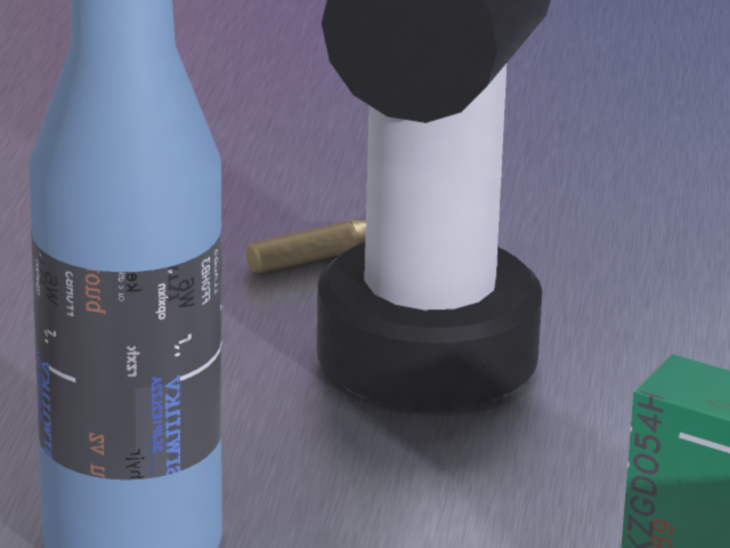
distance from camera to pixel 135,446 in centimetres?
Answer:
87.5 cm
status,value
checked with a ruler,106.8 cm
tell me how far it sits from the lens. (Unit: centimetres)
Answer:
106.8 cm
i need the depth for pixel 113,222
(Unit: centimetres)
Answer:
102.2 cm
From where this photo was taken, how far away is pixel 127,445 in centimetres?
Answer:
106.7 cm
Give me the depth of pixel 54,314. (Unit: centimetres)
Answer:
105.3 cm
